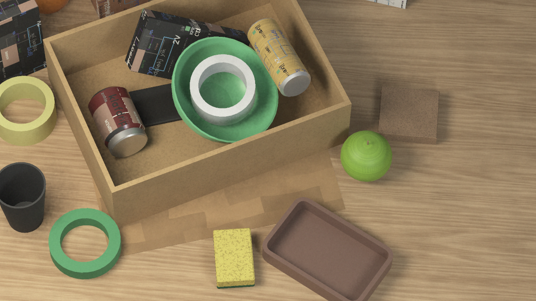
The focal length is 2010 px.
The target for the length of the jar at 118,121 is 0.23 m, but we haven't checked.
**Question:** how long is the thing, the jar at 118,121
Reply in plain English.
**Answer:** 0.11 m.

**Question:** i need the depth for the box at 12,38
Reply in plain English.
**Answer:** I'd estimate 3.18 m.

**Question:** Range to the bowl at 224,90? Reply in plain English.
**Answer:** Its depth is about 3.21 m.

